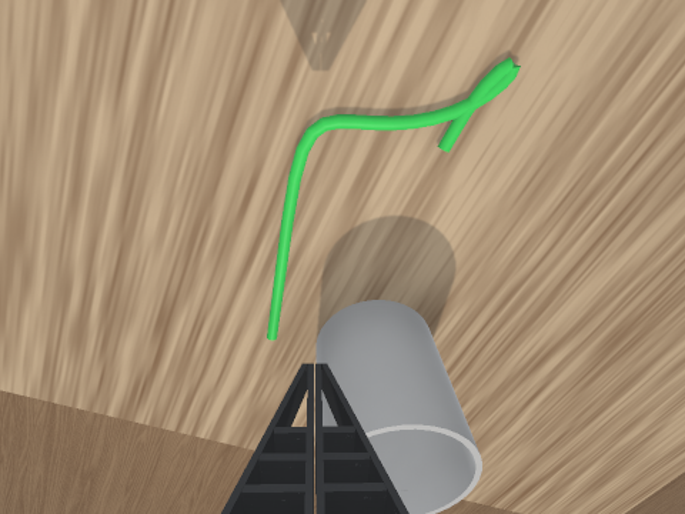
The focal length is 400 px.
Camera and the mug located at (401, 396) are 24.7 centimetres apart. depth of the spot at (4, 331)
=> That's 32.1 centimetres.
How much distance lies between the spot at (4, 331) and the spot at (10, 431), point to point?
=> 251.1 centimetres
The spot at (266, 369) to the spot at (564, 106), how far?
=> 30.9 centimetres
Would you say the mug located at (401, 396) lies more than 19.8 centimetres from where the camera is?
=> yes
